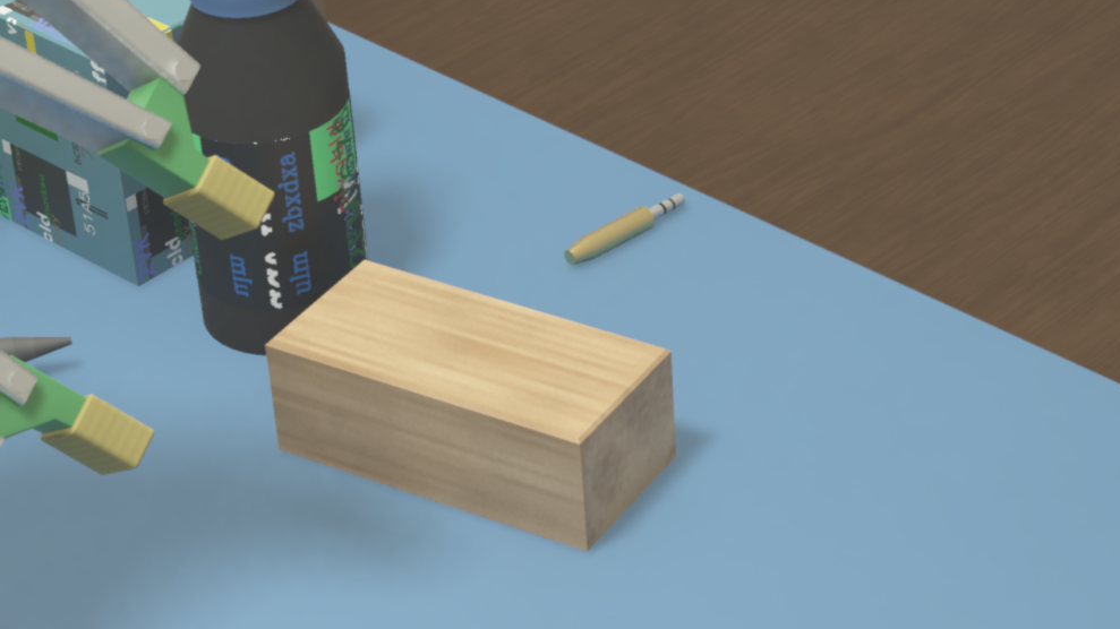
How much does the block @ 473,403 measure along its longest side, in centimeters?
10.5 cm.
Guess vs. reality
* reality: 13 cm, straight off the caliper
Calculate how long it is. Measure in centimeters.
13 cm.
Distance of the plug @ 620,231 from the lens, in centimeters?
109.6 cm.
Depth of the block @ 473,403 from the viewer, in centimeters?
95.1 cm.
